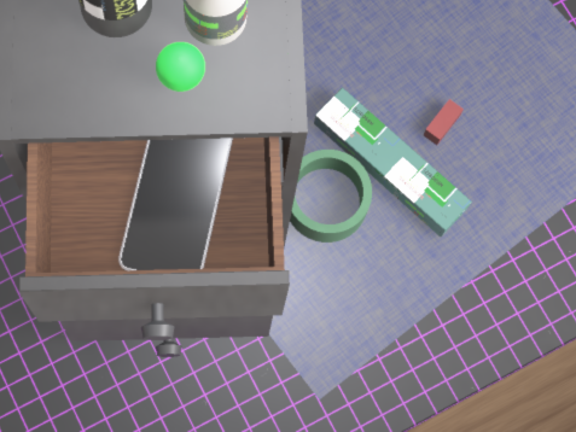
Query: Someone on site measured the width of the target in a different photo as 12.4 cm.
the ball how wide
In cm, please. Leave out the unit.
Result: 3.8
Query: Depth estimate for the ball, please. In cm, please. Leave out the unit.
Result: 116.8
